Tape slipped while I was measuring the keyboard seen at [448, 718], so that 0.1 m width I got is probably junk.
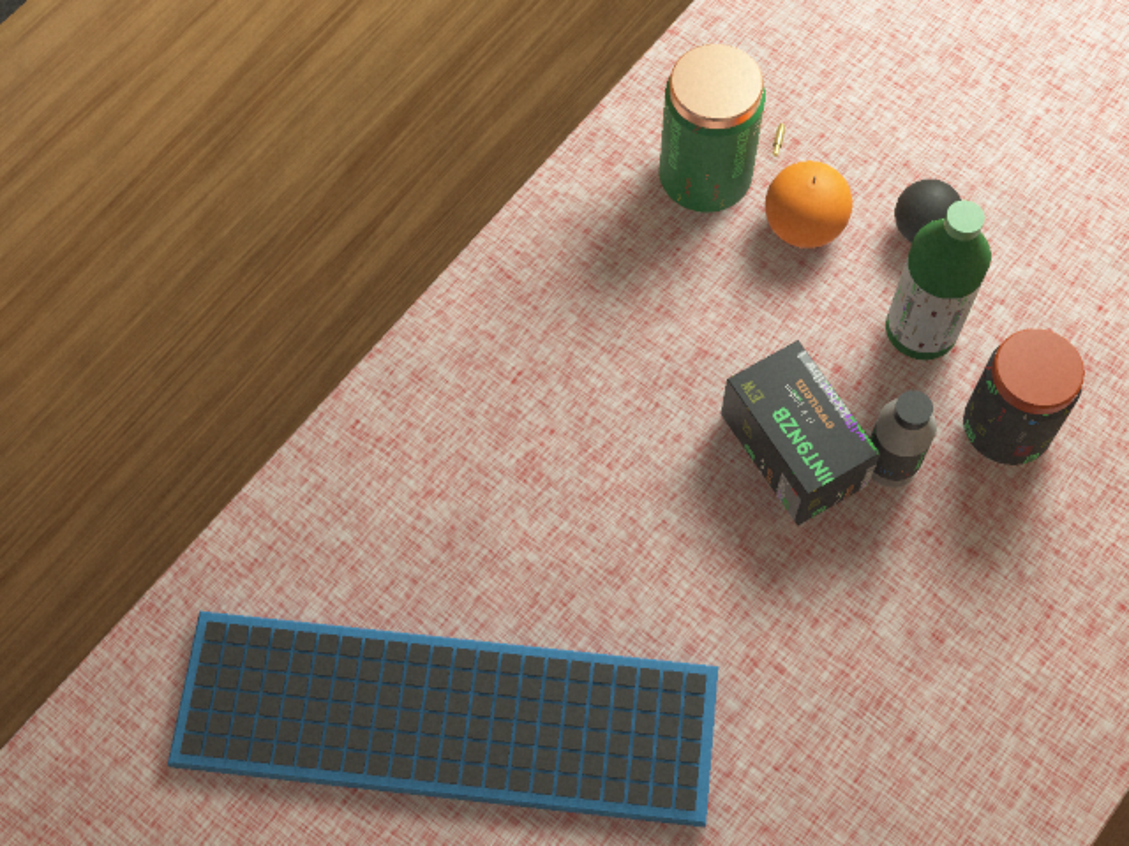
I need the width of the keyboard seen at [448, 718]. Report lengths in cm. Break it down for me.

Distance from the camera ~ 138.6 cm
Edges: (436, 795), (454, 638)
Span in pixels = sqrt((454 - 436)**2 + (795 - 638)**2) = 158 px
Focal length ~ 1710 px
Real span = distance from the camera * span in pixels / focal length = 138.6 * 158 / 1710 = 12.8 cm
